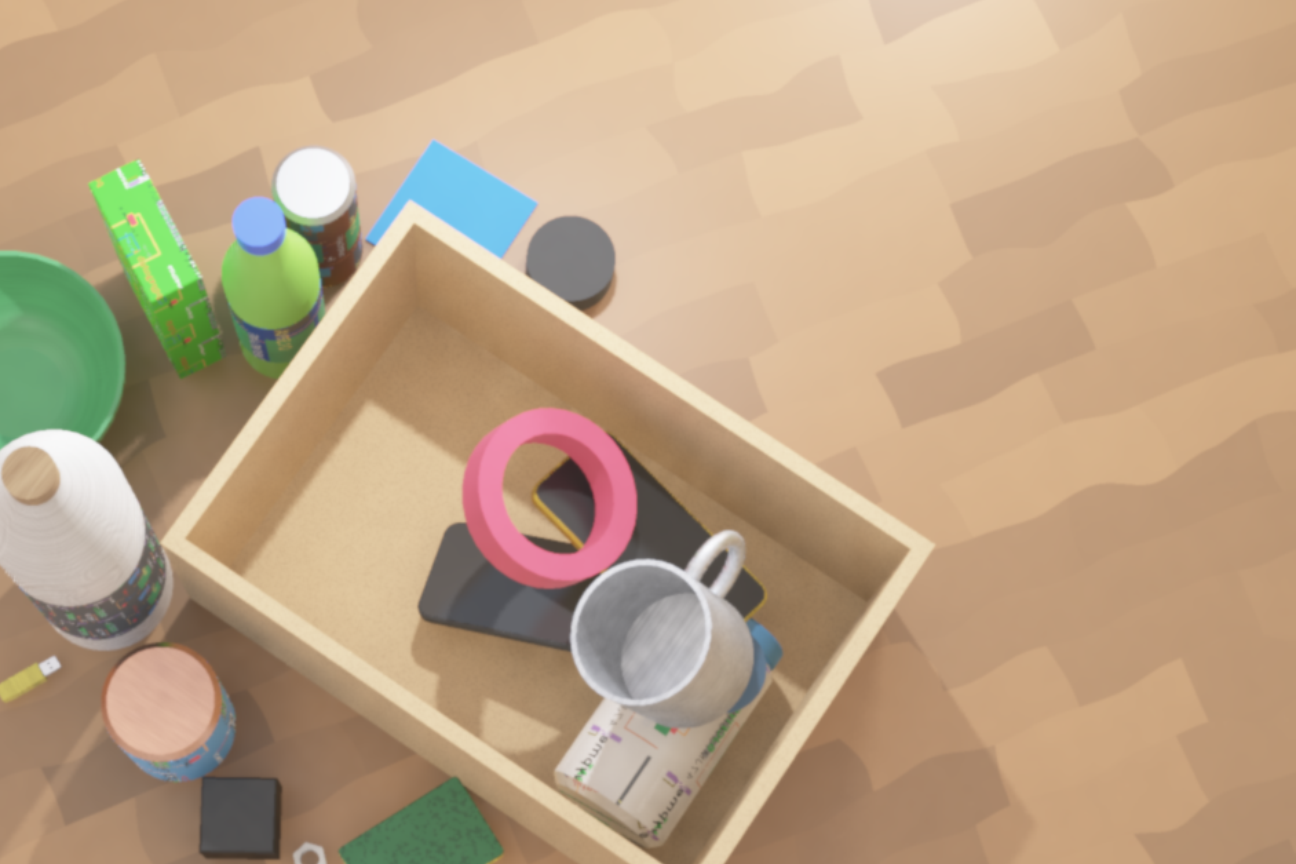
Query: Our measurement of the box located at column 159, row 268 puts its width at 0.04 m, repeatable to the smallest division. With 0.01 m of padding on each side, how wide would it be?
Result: 0.06 m
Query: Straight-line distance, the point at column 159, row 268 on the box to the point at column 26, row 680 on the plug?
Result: 0.31 m
